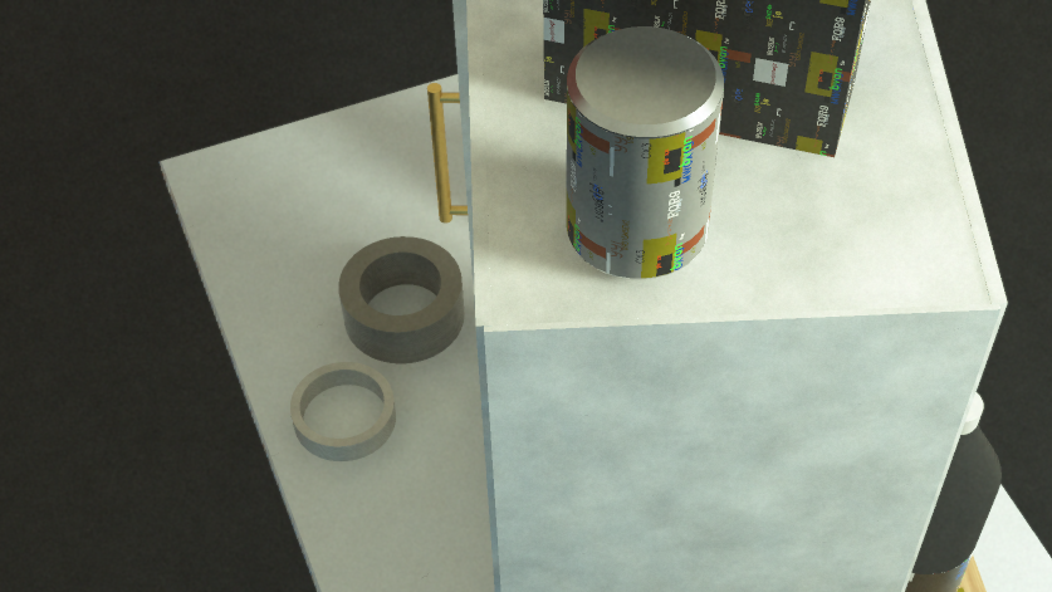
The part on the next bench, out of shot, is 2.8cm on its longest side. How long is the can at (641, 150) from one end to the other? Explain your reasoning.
Depth ≈ 79.8 cm
Endpoints: (645, 27), (645, 278)
Size in the image = 278 − 27 = 251 px
Focal length ≈ 1620 px
Physical size = depth × size in the image / focal length = 79.8 × 251 / 1620 = 12.4 cm
